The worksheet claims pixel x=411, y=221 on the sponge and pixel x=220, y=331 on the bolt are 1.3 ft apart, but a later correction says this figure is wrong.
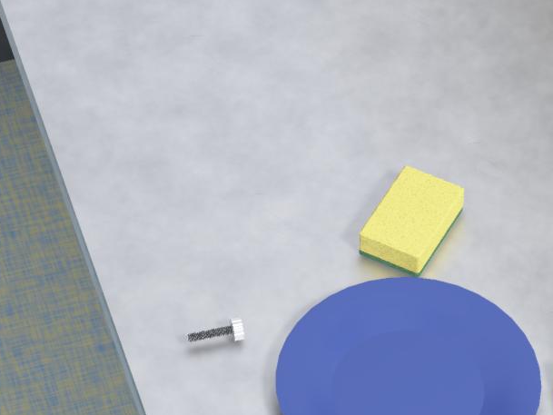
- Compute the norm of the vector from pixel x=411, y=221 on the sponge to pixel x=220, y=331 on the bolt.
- 0.8 ft.
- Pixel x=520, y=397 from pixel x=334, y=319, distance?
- 0.7 ft.
